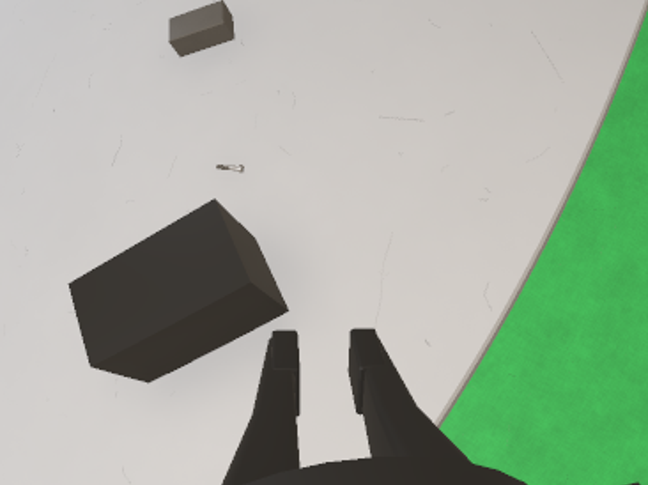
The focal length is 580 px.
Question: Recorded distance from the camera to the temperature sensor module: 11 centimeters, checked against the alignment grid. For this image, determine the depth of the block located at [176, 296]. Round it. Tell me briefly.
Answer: Close to 28 centimeters.

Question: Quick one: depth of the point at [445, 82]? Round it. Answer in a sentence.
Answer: That's 35 centimeters.

